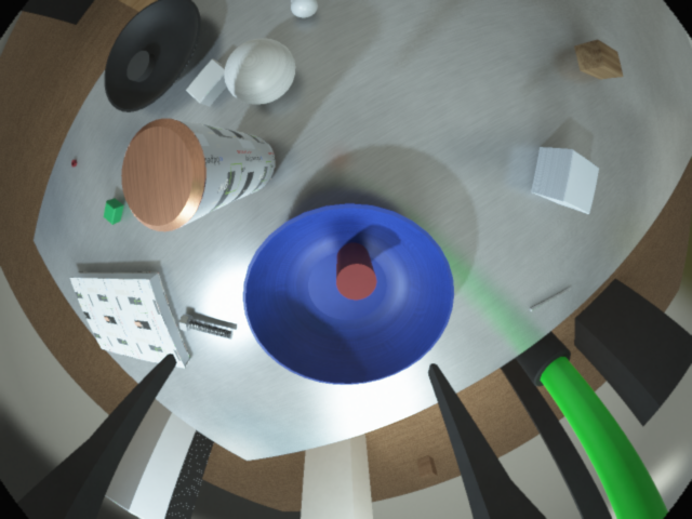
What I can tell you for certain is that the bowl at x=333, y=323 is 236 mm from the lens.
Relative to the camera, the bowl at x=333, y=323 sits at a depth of 236 mm.
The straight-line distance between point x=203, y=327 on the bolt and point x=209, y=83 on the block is 224 mm.
